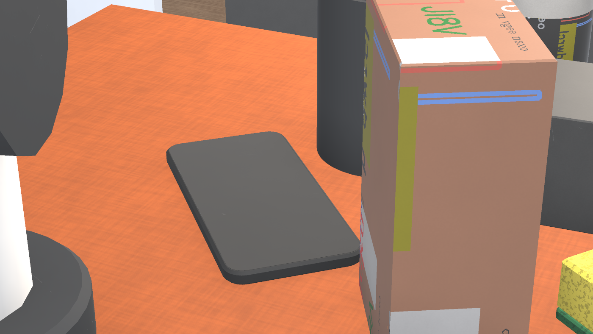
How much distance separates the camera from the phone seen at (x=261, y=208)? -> 64.6 cm.
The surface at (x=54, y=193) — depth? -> The surface at (x=54, y=193) sits about 68 cm away.
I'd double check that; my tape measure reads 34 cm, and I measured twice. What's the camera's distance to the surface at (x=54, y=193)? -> Using the given value, 34 cm.
